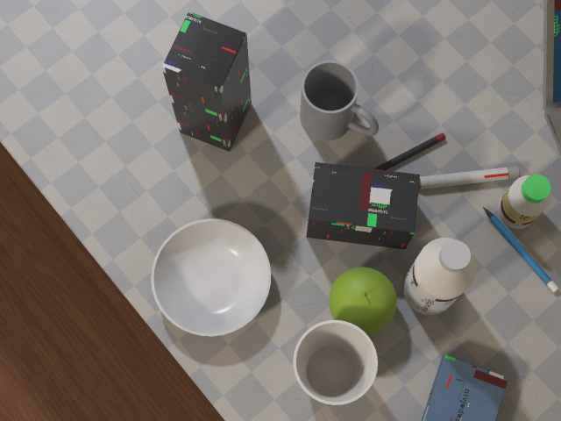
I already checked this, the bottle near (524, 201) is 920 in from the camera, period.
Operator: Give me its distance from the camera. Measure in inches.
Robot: It looks closer to 41.9 in, so I'd double-check that 920 in.
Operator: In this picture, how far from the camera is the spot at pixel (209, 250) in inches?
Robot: 44.2 in.
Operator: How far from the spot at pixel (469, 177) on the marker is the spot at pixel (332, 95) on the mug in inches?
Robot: 7.8 in.
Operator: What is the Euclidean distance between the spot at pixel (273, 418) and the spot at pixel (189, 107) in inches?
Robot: 14.4 in.
